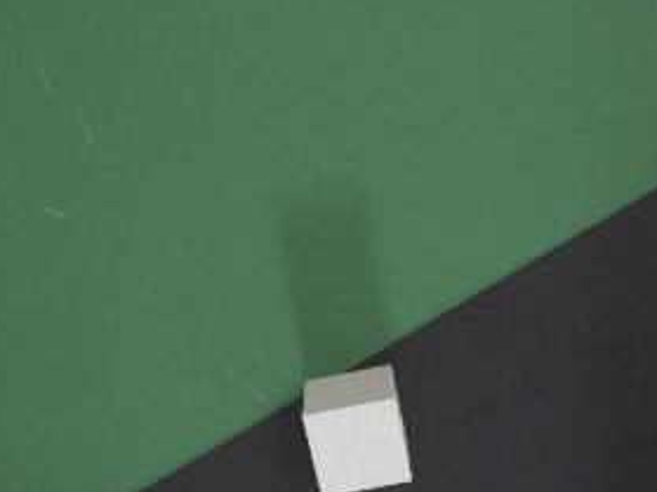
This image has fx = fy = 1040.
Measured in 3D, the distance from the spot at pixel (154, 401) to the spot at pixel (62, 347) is 3 centimeters.
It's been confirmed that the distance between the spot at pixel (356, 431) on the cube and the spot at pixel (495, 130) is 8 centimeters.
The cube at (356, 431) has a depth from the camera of 25 centimeters.
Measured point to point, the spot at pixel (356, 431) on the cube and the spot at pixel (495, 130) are 8 centimeters apart.
